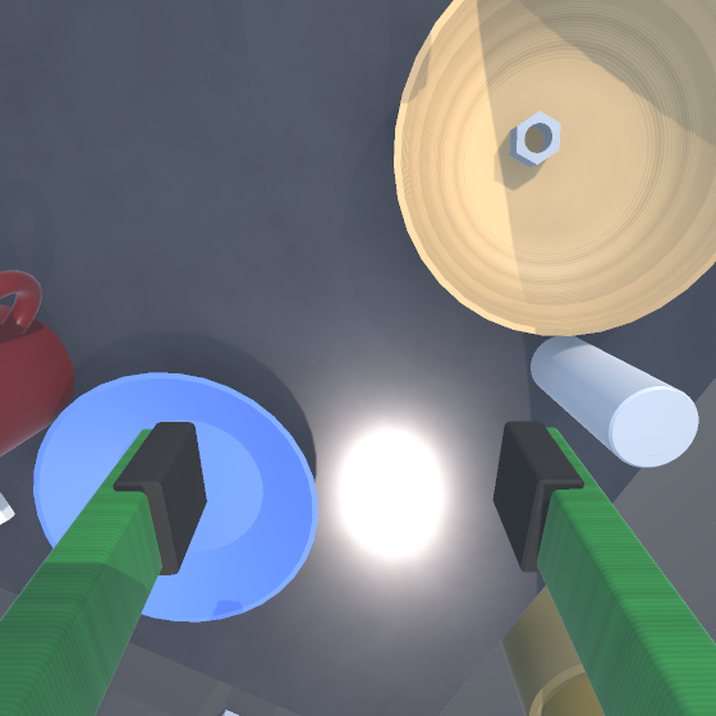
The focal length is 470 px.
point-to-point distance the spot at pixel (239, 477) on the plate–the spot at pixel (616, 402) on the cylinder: 19.6 centimeters
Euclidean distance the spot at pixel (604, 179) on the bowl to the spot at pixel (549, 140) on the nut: 3.5 centimeters
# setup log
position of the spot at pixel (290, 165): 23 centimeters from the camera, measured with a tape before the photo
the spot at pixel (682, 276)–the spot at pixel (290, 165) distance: 19 centimeters
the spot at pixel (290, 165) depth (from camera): 23 centimeters
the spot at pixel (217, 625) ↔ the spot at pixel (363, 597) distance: 9.8 centimeters
